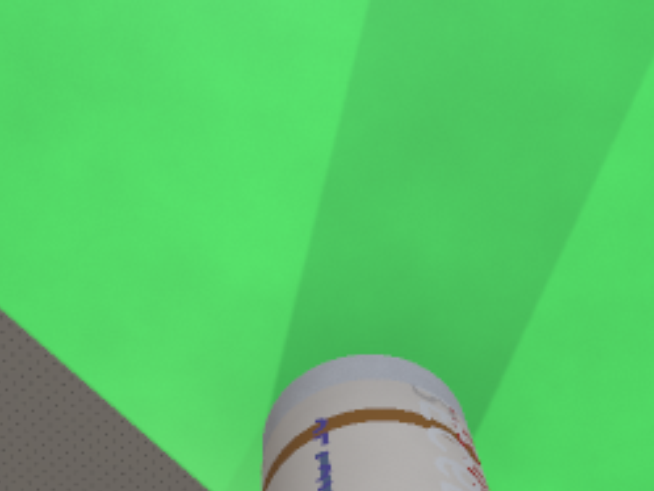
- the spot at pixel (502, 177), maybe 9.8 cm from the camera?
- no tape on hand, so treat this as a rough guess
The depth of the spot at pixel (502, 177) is 27.2 cm.
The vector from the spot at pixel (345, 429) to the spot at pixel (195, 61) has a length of 10.6 cm.
